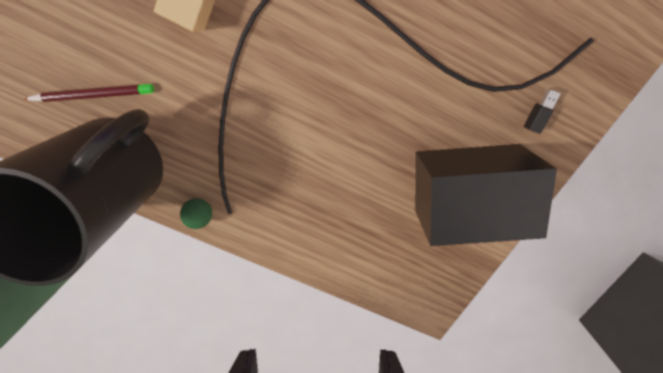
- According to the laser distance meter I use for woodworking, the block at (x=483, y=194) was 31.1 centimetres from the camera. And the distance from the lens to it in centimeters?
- 31.1 centimetres
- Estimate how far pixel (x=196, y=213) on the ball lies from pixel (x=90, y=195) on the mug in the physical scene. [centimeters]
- About 10.4 centimetres
